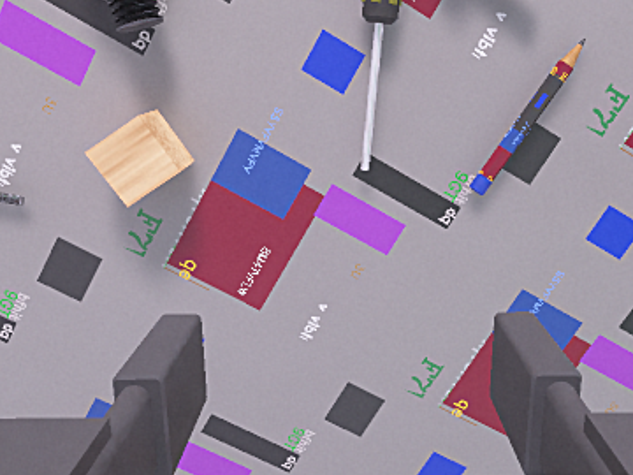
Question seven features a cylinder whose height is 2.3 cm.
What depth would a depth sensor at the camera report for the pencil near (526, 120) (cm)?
34.4 cm
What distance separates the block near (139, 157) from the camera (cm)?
33.2 cm
